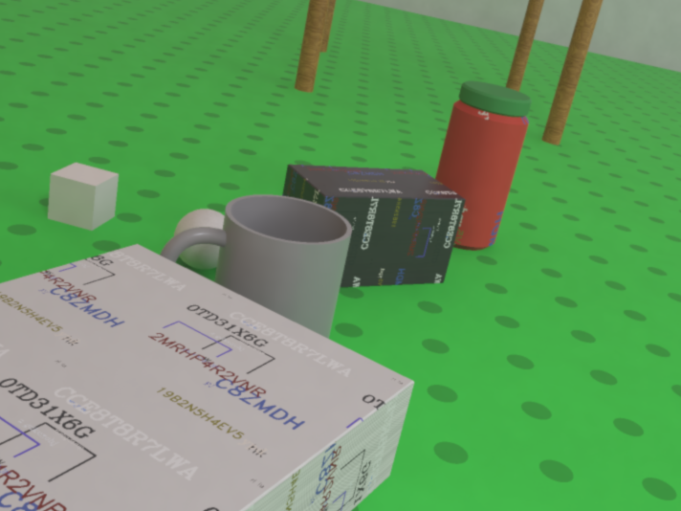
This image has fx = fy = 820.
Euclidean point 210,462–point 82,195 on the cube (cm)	35.2
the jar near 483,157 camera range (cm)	69.5
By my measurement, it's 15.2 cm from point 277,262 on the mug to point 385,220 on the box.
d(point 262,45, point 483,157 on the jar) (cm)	88.9
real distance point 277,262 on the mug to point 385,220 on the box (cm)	15.2
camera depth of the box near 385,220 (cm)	60.1
